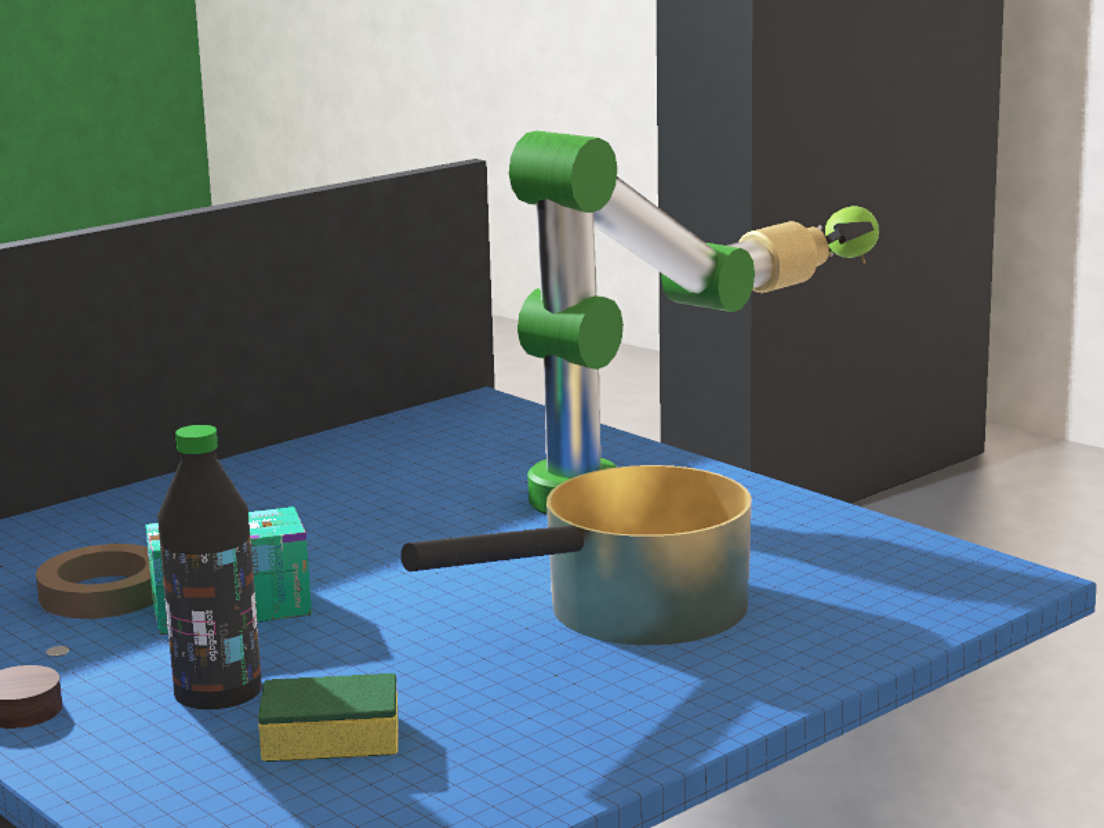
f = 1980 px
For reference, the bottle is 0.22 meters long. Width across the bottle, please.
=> Approximately 0.07 meters
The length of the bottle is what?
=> 0.22 meters
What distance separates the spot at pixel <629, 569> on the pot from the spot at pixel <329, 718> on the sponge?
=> Approximately 0.29 meters
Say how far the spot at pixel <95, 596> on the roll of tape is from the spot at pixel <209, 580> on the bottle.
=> Approximately 0.24 meters
